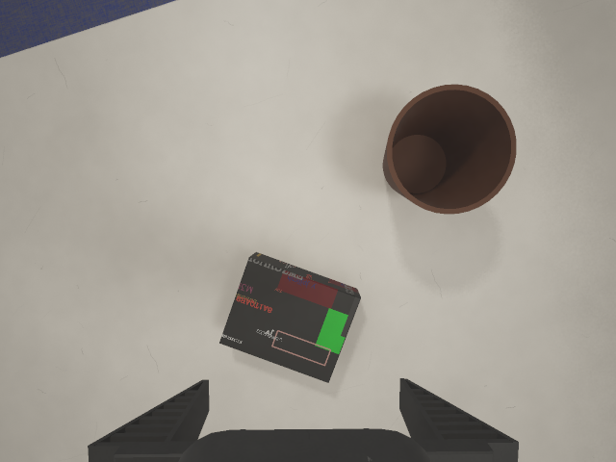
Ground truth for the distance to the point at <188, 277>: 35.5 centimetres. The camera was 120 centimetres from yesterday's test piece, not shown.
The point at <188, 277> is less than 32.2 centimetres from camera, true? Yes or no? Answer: No.
